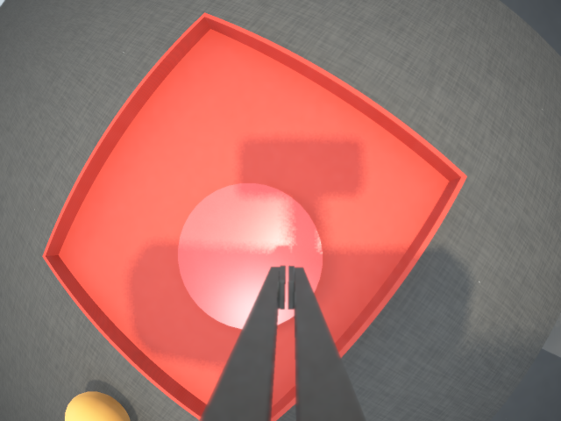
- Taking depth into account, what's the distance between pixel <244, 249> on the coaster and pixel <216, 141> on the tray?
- 6.9 centimetres.
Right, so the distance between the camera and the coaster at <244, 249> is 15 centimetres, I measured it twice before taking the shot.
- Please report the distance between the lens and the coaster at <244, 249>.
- 15 centimetres.
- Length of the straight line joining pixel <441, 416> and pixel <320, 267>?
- 15.8 centimetres.
